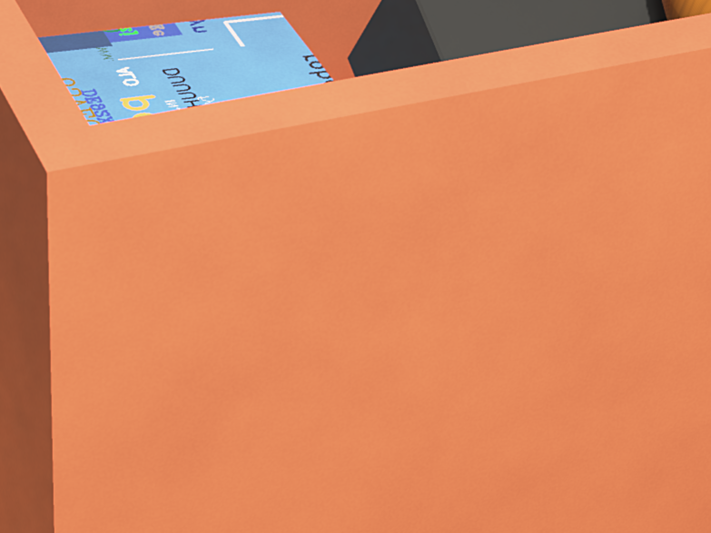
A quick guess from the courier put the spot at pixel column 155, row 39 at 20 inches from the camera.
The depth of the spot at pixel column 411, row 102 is 17 inches.
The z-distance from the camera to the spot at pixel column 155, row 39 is 26 inches.
